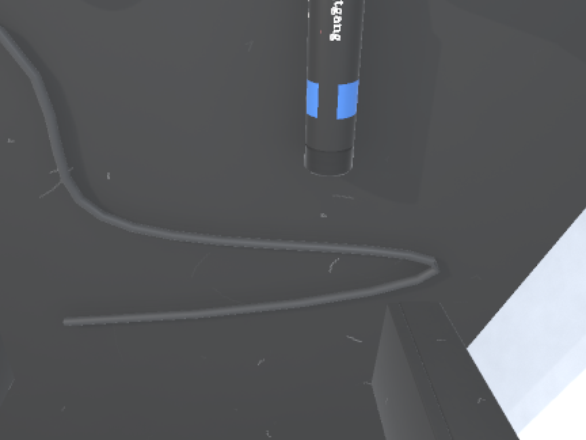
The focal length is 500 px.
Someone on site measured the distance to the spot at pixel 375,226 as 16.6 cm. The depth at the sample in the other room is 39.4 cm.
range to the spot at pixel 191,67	13.4 cm
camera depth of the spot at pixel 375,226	16.6 cm
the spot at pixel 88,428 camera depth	20.7 cm
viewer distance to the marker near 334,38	12 cm
